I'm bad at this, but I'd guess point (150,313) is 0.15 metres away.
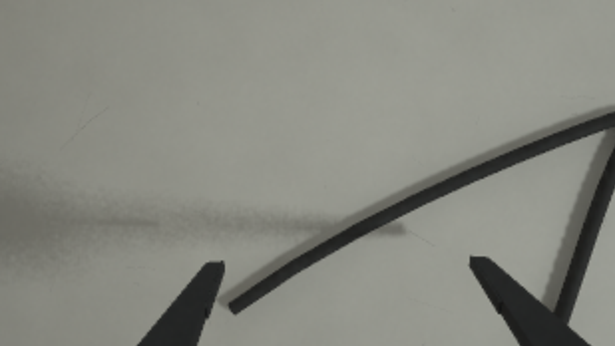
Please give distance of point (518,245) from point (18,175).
approximately 0.206 metres
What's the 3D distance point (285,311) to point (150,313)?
approximately 0.055 metres
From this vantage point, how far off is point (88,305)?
approximately 0.194 metres
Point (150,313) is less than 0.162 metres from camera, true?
no
